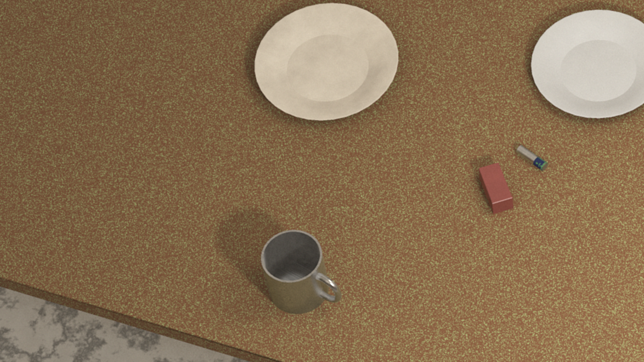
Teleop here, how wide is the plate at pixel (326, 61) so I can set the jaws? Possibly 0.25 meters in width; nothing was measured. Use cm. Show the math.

Distance ≈ 367.3 cm
Endpoints: (255, 61), (397, 61)
Size in pixels = 397 − 255 = 142 px
Focal length ≈ 2430 px
Physical size = distance × size in pixels ÷ focal length = 367.3 × 142 ÷ 2430 = 21.5 cm
